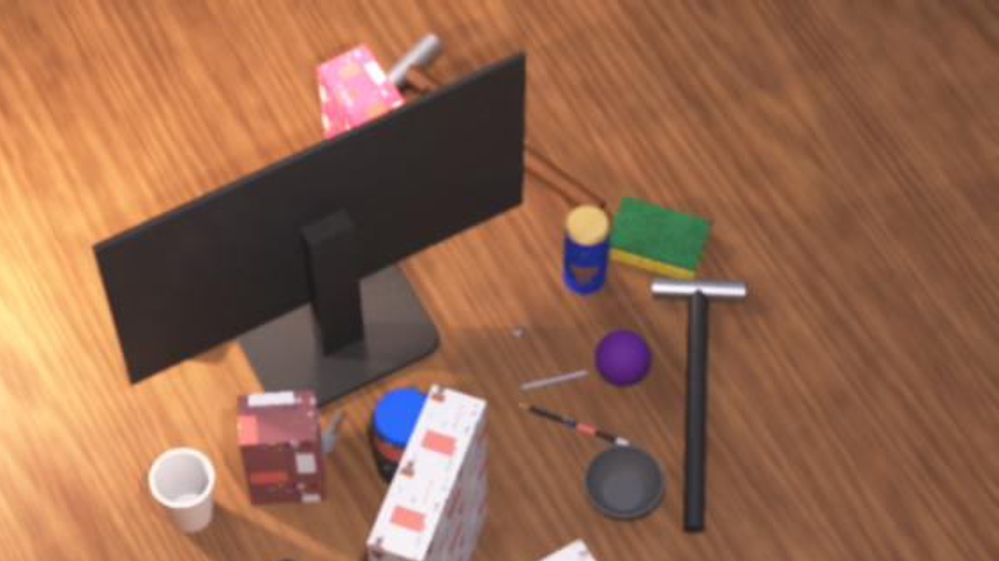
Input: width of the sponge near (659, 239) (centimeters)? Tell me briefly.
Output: In reality, the sponge near (659, 239) is 8 cm wide.
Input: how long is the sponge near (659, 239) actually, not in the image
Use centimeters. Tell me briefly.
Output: The longest visible dimension of the sponge near (659, 239) is 11 cm.
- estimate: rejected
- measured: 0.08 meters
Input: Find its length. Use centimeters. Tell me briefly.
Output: The overall length of the sponge near (659, 239) works out to 8 cm.
